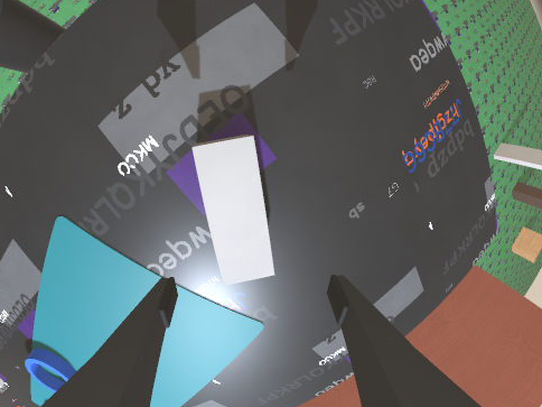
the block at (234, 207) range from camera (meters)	0.171
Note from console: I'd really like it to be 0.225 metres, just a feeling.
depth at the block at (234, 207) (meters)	0.171
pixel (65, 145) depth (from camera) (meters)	0.167
